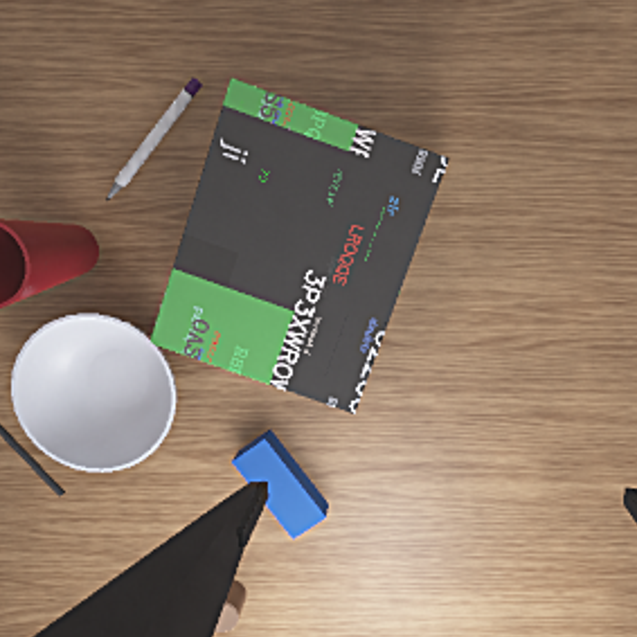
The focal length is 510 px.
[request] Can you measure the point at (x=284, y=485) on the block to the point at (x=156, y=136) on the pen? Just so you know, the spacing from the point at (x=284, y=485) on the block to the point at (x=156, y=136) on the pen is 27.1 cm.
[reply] 27.1 cm
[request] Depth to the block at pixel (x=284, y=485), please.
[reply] roughly 40.4 cm
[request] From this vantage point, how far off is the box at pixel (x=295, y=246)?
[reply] roughly 30.6 cm
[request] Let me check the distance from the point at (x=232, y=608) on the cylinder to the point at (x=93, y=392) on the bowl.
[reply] roughly 19.6 cm
